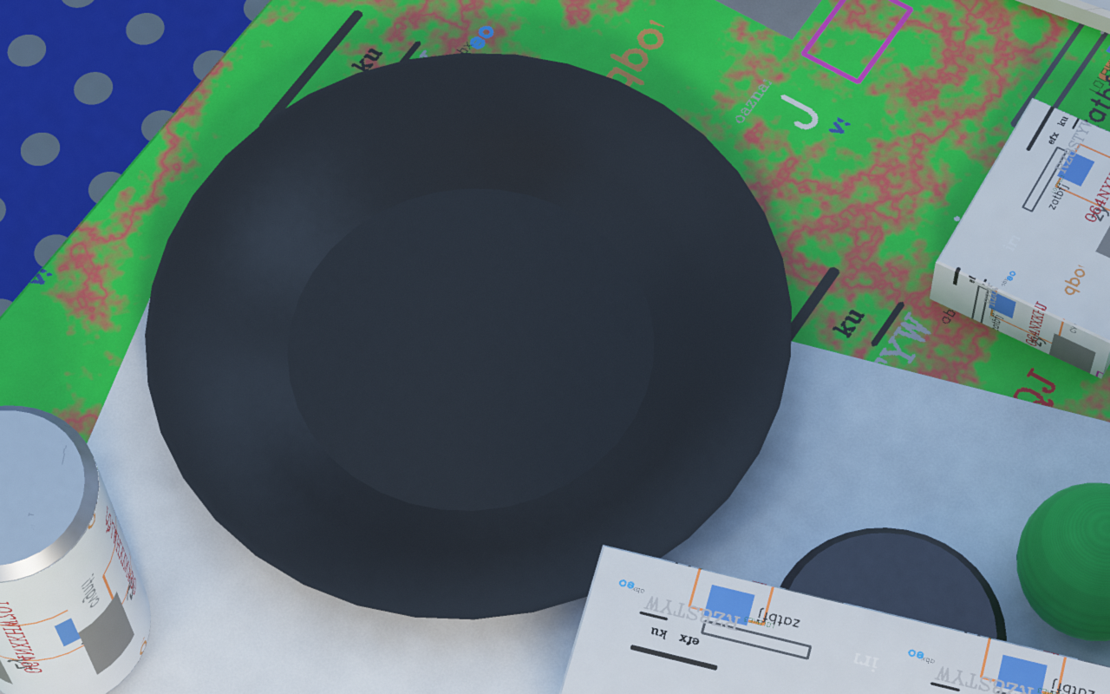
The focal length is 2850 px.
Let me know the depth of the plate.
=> Roughly 44 in.
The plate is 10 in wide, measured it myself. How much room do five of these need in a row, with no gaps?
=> 50 in.
